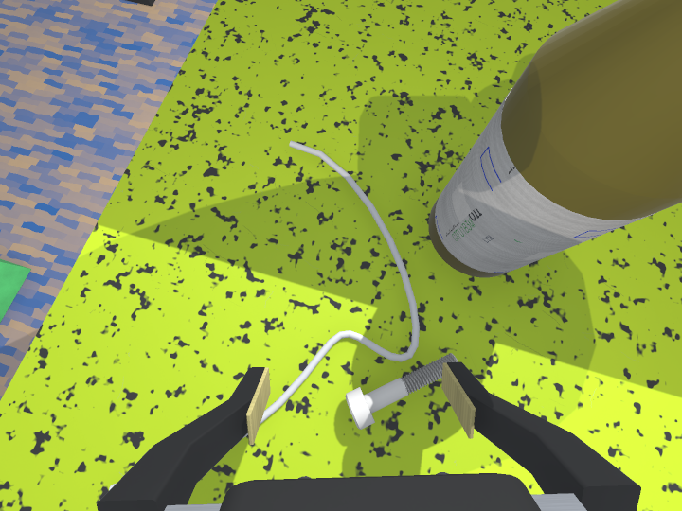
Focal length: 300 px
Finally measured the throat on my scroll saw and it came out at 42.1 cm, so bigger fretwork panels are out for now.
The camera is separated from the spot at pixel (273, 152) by 21.8 cm.
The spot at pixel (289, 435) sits 17 cm from the camera.
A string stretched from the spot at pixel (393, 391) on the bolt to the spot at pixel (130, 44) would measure 177.5 cm.
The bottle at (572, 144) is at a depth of 8.5 cm.
